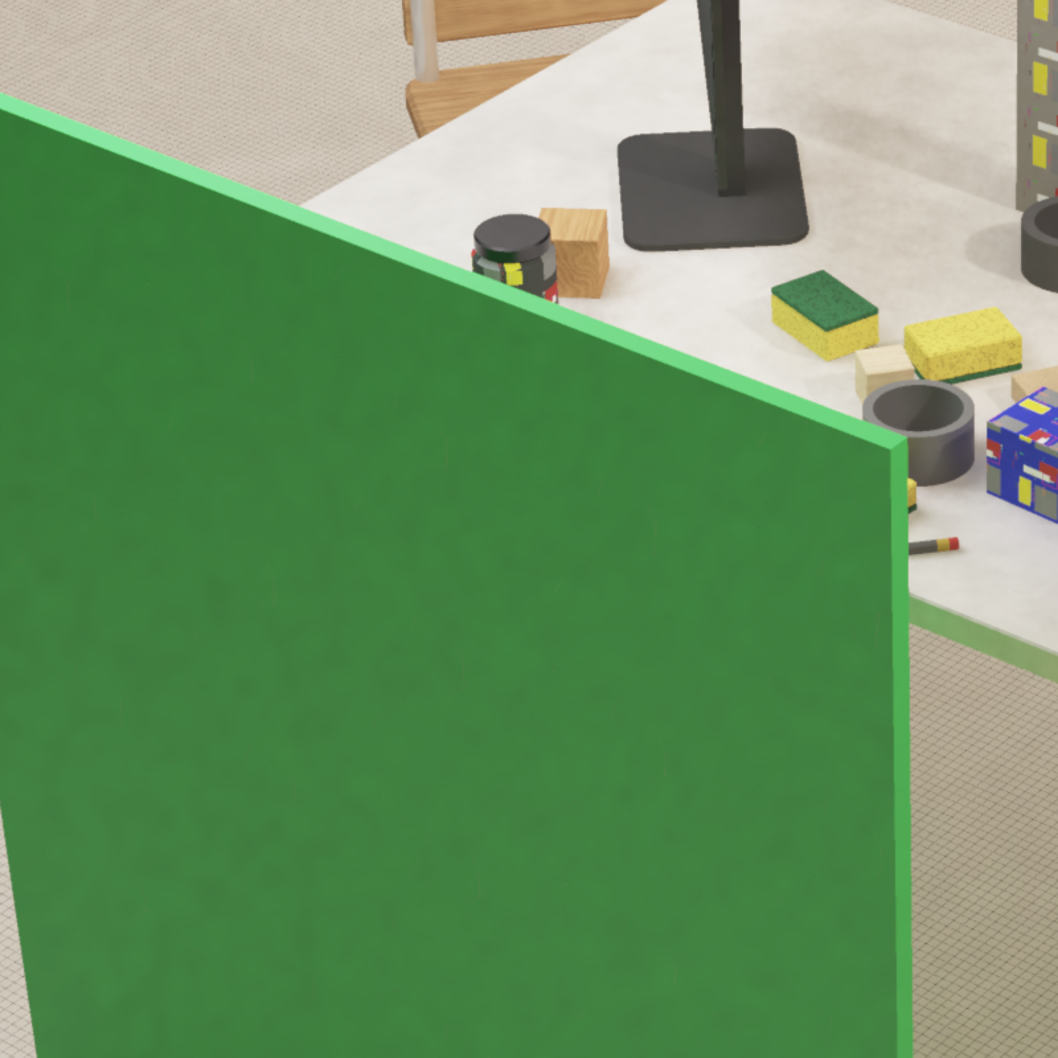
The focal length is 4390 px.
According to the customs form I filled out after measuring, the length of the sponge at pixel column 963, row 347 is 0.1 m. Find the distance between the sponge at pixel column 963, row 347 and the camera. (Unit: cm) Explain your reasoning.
True span = 10.0 cm (as stated)
Edges: (910, 358), (1020, 335)
Span in the image = √((1020 − 910)² + (358 − 335)²) = 112 px
Distance = focal length × true span ÷ span in the image = 4390 × 10.0 ÷ 112 = 392.0 cm
